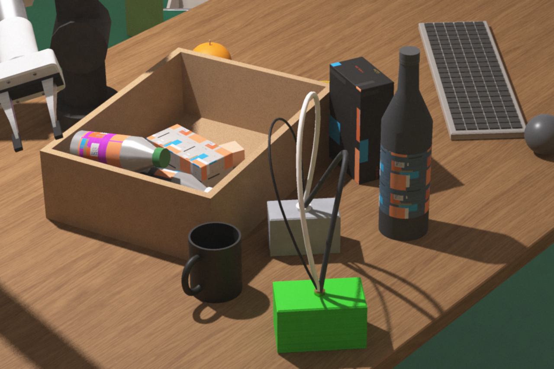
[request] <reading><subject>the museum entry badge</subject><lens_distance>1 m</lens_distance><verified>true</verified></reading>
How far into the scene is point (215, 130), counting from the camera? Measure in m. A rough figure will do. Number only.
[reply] 2.8
